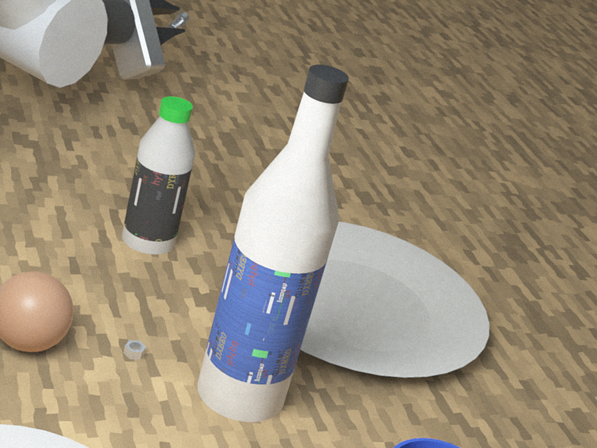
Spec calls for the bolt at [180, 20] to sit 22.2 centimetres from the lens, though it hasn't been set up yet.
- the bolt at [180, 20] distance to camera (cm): 144.5
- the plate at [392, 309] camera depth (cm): 115
